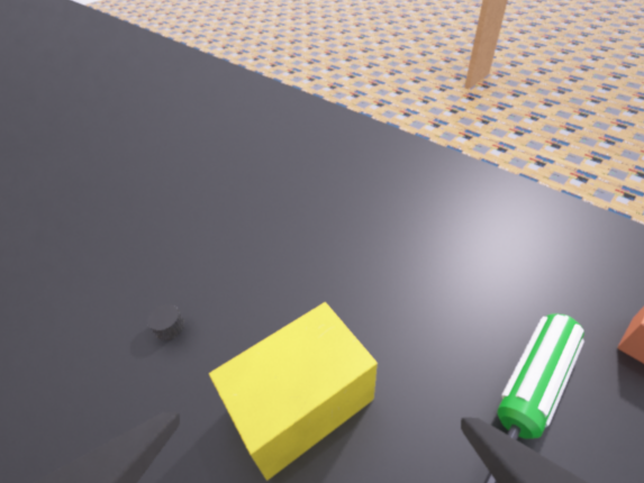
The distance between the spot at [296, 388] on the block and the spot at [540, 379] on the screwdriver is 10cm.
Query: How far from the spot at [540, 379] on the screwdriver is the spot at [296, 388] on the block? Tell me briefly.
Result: Straight line: 10cm.
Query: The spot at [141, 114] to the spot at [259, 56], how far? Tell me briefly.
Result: 207.7cm
